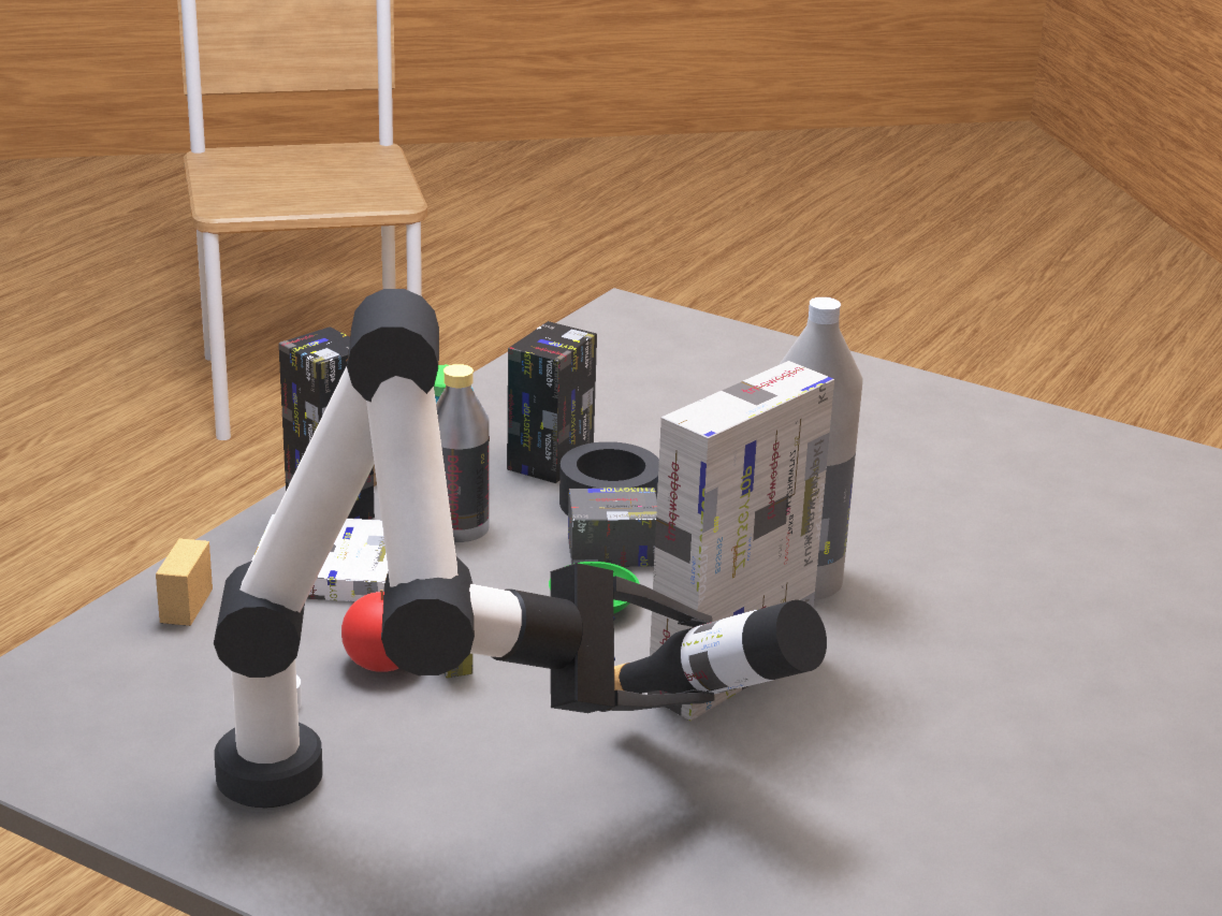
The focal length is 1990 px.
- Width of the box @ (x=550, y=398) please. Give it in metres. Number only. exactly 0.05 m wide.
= 0.05
